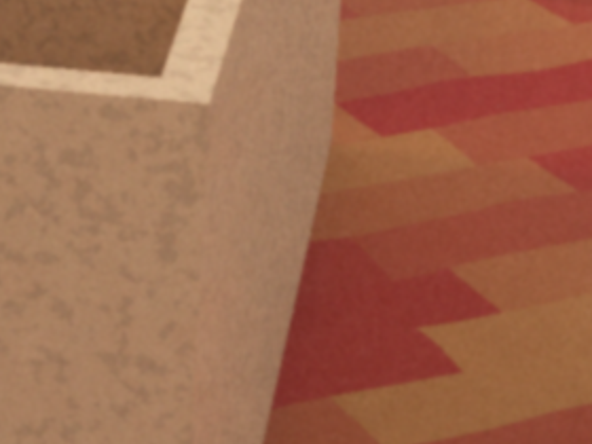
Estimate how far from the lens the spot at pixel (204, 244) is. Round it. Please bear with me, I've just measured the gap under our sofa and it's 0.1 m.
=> Somewhere near 0.73 m.
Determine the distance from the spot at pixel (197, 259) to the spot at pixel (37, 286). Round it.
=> It's about 0.03 m.
